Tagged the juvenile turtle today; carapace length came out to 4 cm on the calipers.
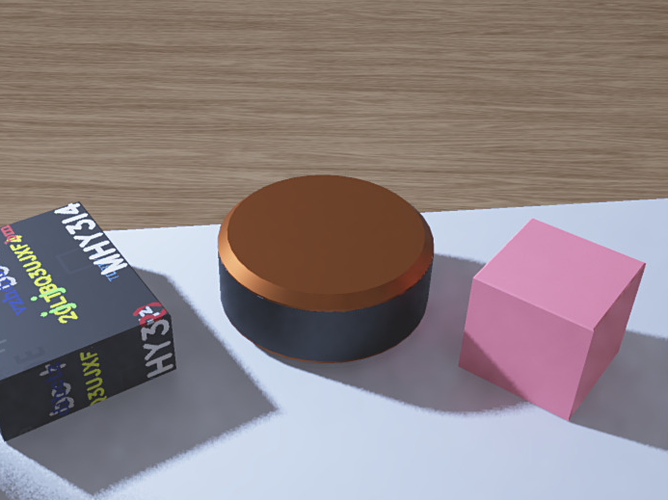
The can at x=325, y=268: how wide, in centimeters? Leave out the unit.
8
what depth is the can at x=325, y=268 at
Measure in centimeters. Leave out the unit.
35.5
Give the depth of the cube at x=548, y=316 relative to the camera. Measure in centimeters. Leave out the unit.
32.3
